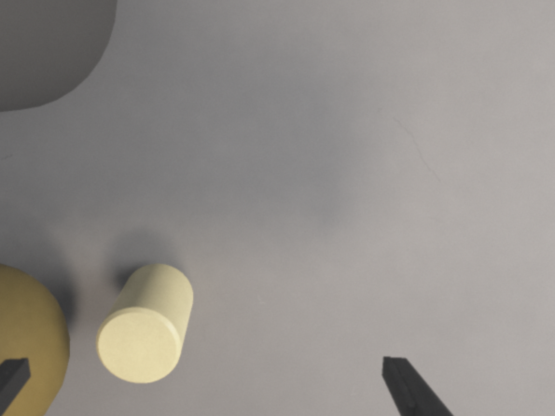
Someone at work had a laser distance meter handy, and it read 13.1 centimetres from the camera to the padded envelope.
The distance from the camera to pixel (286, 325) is 19.5 centimetres.
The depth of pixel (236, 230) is 18.2 centimetres.
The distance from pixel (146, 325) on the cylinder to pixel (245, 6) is 11.4 centimetres.
